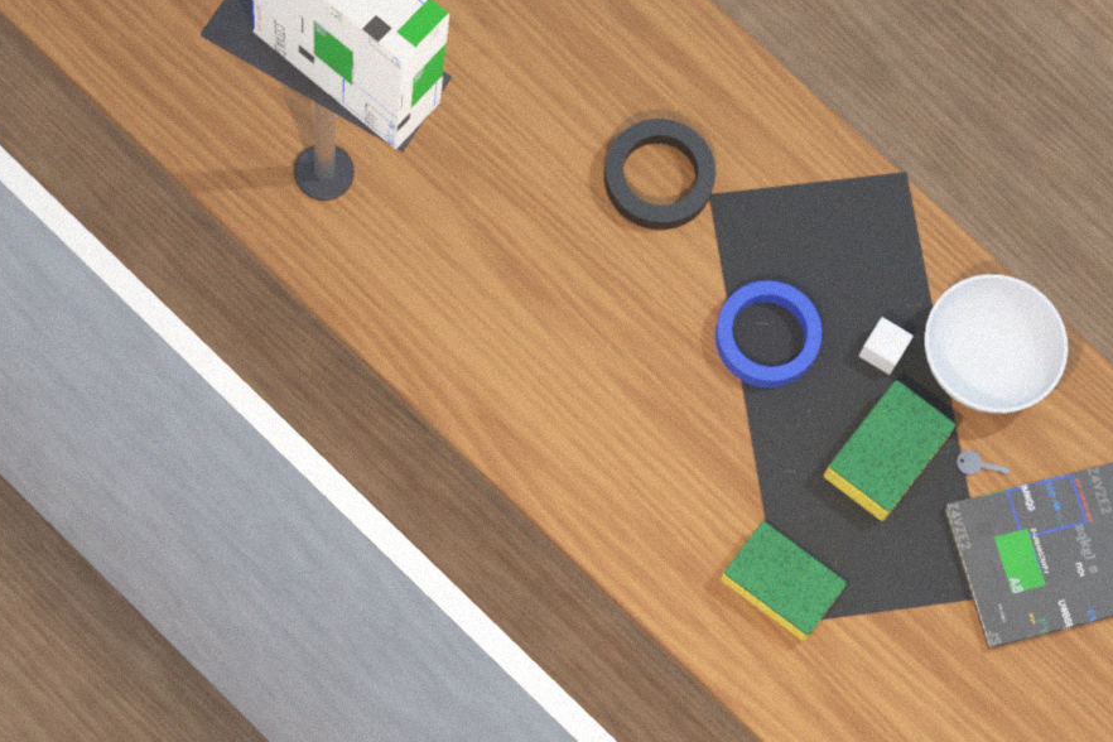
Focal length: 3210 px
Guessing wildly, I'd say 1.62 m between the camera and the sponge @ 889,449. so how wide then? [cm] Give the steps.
Distance ≈ 314.2 cm
Opposite edges: (858, 426), (919, 473)
Size in the image = √((919 - 858)² + (473 - 426)²) = 77 px
Actual size = distance · size in the image / focal length = 314.2 · 77 / 3210 = 7.5 cm
